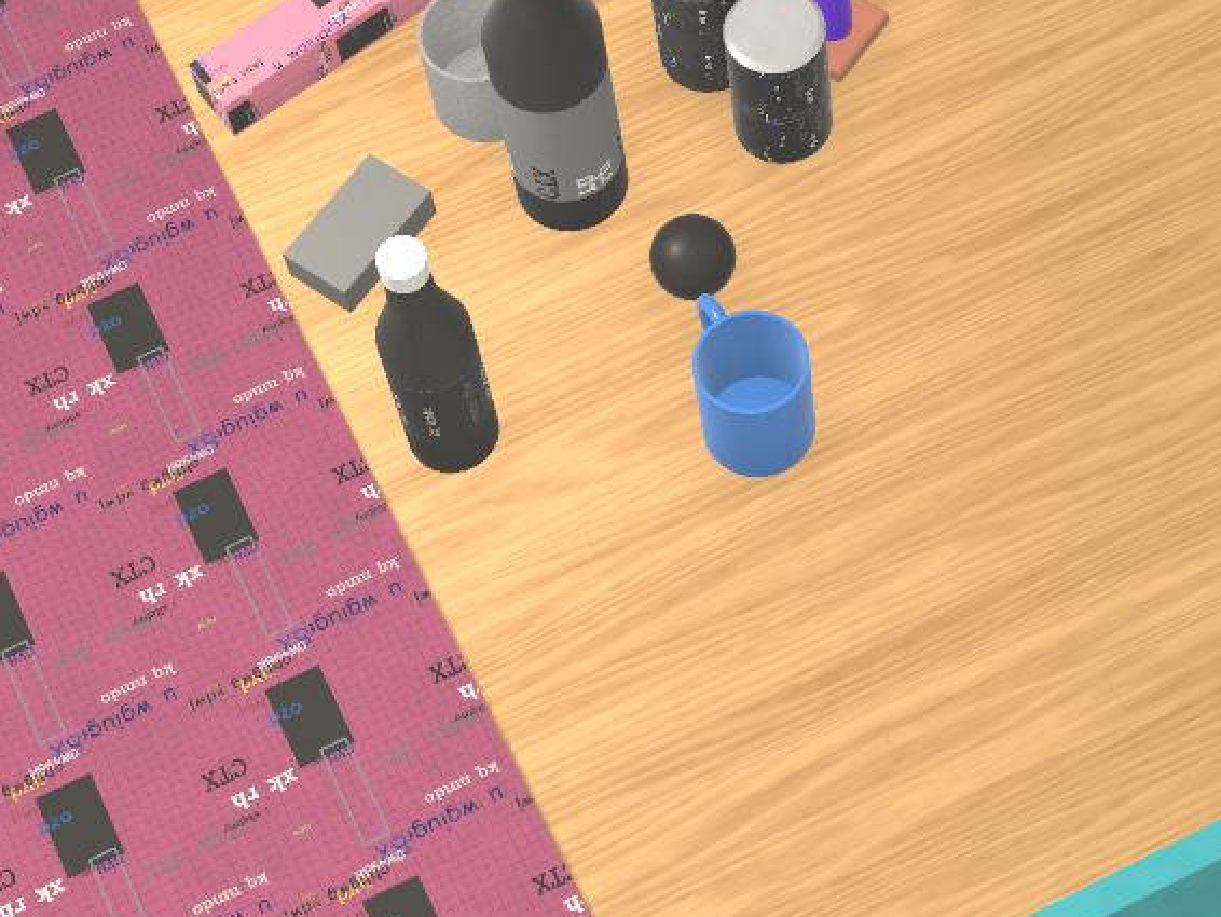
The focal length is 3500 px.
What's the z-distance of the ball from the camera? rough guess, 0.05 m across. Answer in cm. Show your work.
Physical size ~ 5.4 cm
Endpoints: (650, 256), (734, 256)
Size in the image = 734 - 650 = 84 px
Depth = focal length * physical size / size in the image = 3500 * 5.4 / 84 = 225.0 cm
